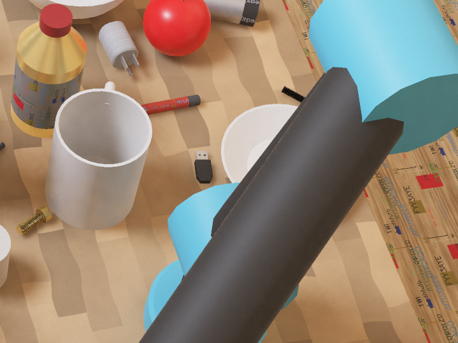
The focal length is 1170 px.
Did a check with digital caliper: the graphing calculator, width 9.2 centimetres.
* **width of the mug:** 9 centimetres
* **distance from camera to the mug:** 115 centimetres
